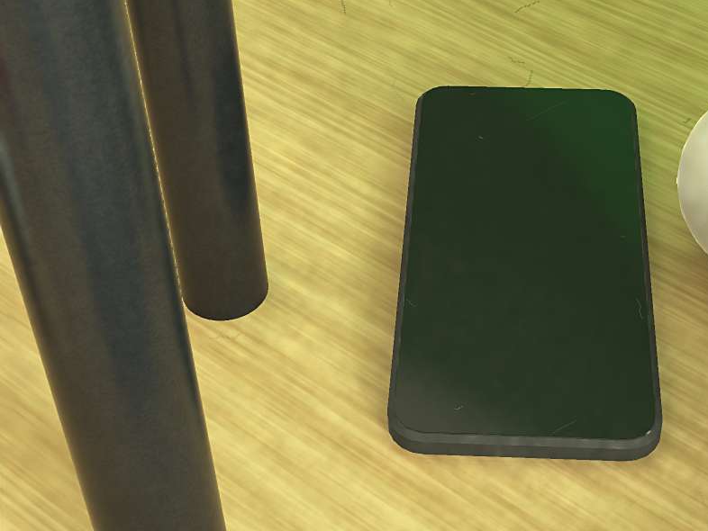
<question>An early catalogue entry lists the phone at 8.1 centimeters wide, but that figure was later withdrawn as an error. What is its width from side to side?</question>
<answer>7 centimeters</answer>
